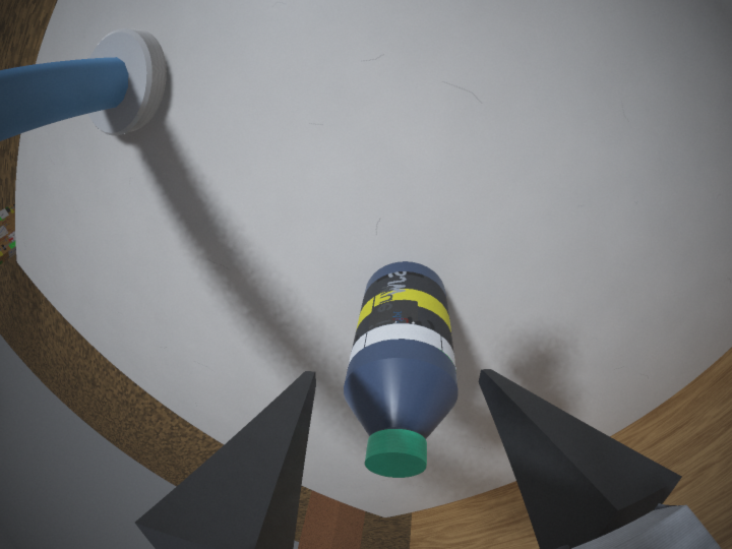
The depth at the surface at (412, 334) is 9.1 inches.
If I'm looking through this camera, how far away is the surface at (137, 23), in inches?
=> 8.3 inches
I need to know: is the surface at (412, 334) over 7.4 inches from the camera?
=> Yes
